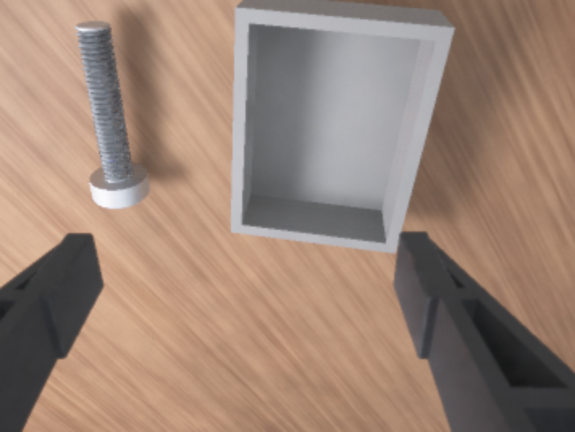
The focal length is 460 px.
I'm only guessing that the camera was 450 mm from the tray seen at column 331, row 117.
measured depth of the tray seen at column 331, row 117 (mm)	231
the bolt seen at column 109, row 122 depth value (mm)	223
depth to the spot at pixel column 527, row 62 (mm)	209
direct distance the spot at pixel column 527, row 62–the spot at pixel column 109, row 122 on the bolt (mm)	199
